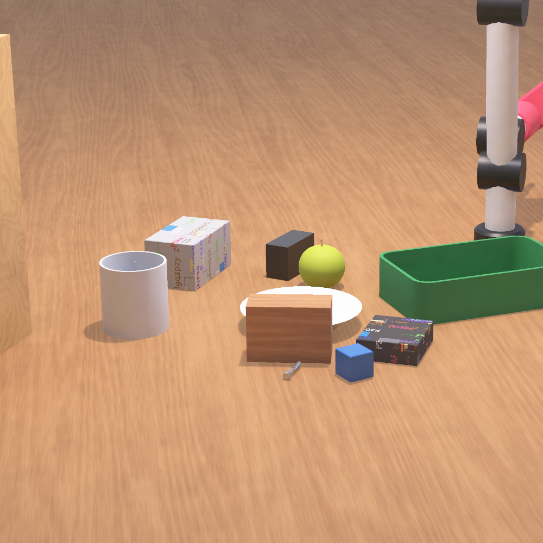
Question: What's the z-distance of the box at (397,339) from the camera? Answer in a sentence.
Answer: In camera coordinates, the box at (397,339) has a depth of 5.4 ft.

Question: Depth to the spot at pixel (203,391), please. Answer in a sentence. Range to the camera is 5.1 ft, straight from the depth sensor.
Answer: The spot at pixel (203,391) sits 5.1 ft from the camera.

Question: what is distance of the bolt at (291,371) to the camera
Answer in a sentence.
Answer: In camera coordinates, the bolt at (291,371) has a depth of 5.2 ft.

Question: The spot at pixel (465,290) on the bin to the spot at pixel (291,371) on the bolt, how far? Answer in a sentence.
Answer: Between the spot at pixel (465,290) on the bin and the spot at pixel (291,371) on the bolt, the distance is 0.9 ft.

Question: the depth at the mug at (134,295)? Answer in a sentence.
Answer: The distance from the camera to the mug at (134,295) is 5.6 ft.

